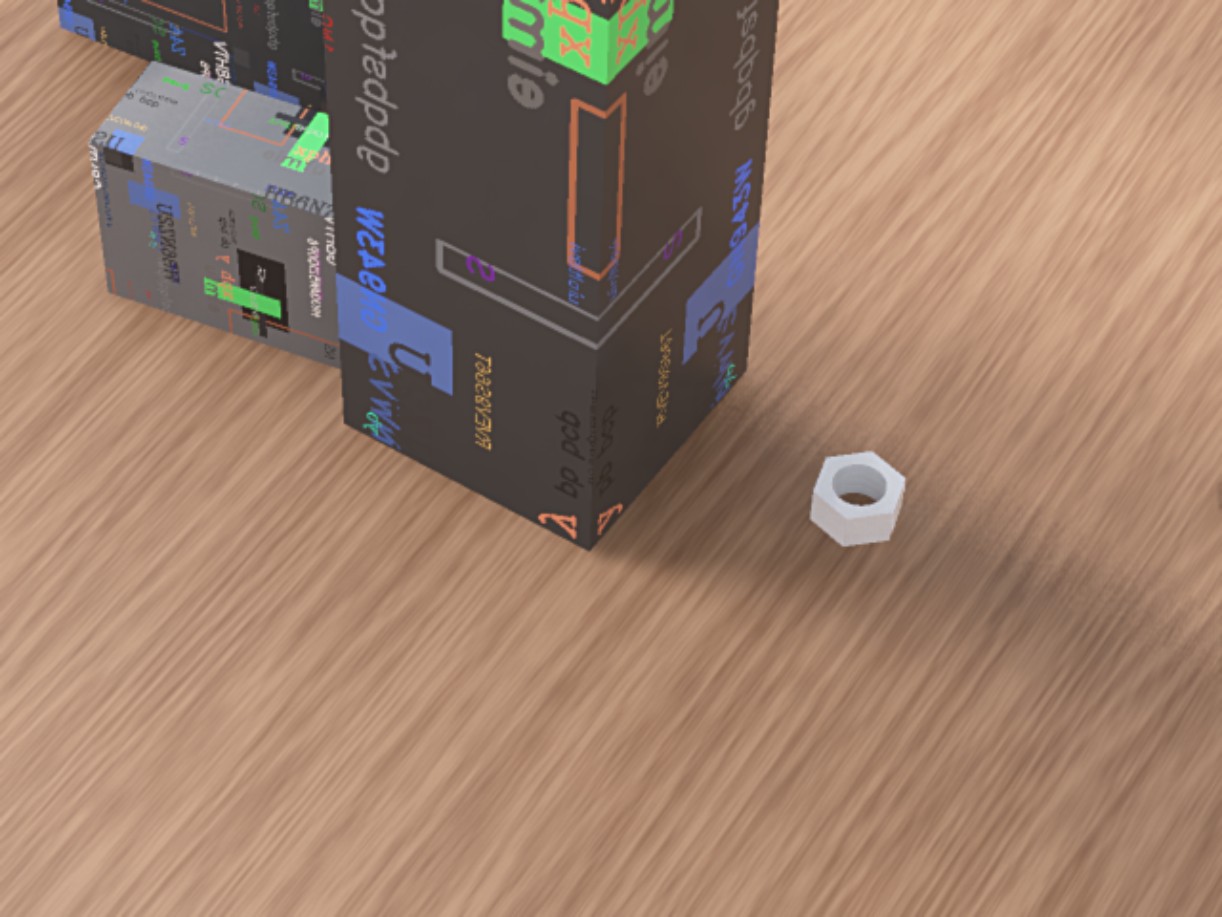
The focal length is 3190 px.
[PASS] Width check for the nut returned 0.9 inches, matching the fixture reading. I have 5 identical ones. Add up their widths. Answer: 4.5 inches.
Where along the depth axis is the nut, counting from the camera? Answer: 33 inches.
